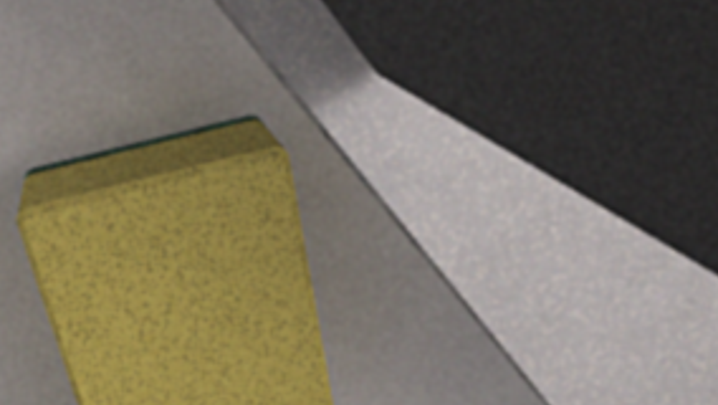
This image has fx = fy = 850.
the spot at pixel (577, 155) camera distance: 62.7 cm
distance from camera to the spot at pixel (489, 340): 30.2 cm
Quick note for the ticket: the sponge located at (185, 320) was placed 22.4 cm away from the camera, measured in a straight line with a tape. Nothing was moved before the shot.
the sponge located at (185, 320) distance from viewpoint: 22.4 cm
